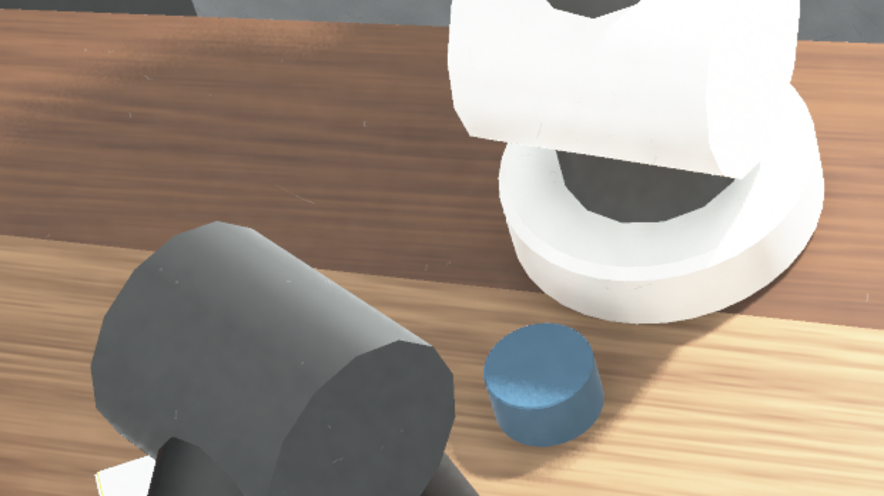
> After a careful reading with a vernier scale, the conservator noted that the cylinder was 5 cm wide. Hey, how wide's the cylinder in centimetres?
5
